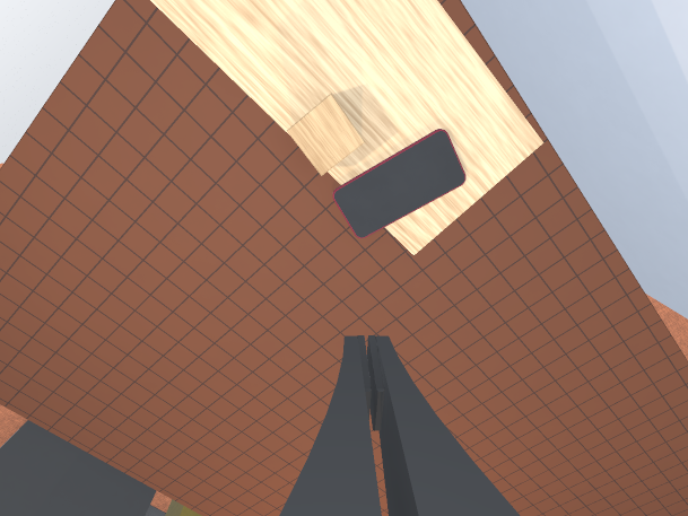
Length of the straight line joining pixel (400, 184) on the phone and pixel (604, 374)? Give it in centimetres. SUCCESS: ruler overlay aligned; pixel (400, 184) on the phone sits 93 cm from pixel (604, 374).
93 cm.
